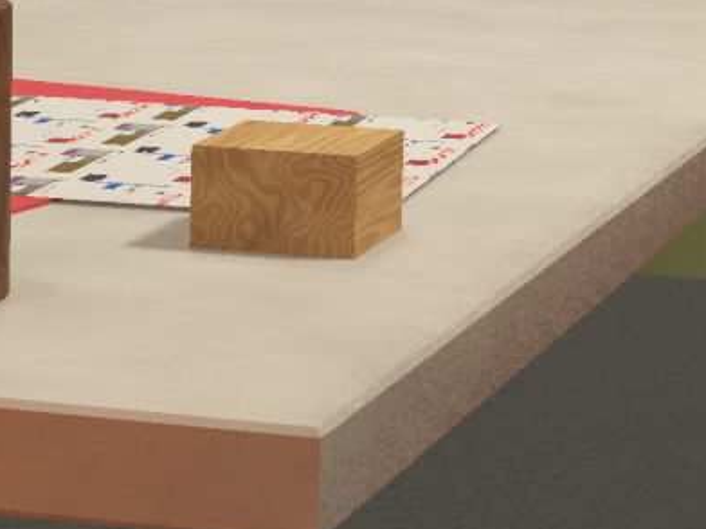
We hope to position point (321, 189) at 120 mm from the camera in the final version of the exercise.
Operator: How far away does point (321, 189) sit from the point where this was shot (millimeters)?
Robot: approx. 1027 mm
